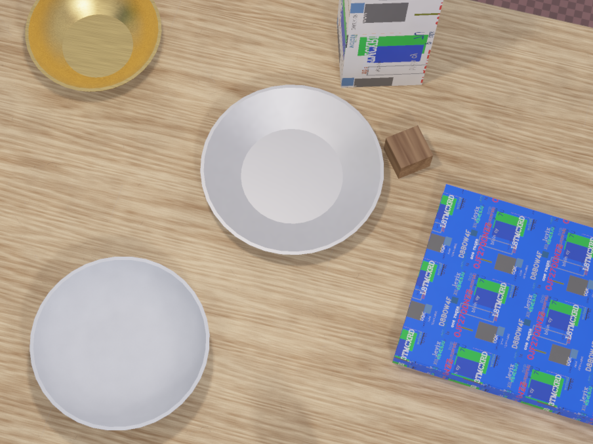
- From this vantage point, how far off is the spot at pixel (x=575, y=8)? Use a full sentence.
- The camera is separated from the spot at pixel (x=575, y=8) by 204 cm.
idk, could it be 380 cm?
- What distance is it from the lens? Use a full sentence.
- The depth of the spot at pixel (x=575, y=8) is 204 cm.
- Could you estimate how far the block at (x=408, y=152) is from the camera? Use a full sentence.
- The block at (x=408, y=152) sits 116.9 cm from the camera.
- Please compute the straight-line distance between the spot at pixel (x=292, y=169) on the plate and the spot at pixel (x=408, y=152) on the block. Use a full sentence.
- The Euclidean distance from the spot at pixel (x=292, y=169) on the plate to the spot at pixel (x=408, y=152) on the block measures 10.8 cm.
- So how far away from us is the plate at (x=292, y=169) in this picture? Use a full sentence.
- Relative to the camera, the plate at (x=292, y=169) sits at a depth of 118.5 cm.
